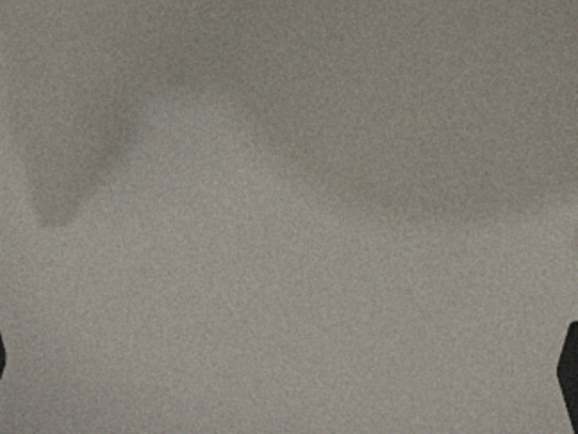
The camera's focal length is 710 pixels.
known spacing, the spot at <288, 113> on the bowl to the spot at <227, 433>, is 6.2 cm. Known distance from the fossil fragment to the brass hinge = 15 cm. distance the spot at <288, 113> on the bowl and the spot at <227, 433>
6.2 cm

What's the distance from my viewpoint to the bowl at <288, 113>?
9.2 cm

